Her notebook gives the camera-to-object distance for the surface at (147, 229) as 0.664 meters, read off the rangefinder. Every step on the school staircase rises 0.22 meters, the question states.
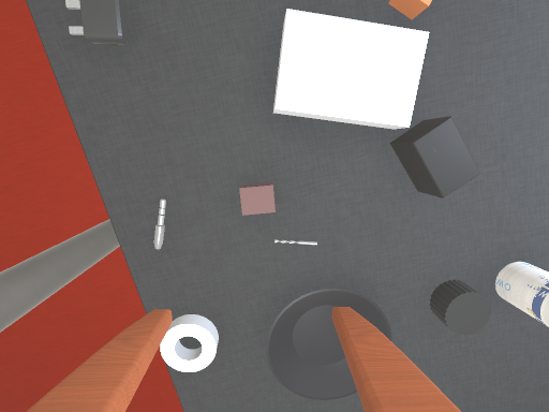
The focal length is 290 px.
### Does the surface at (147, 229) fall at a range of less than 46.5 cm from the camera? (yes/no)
no

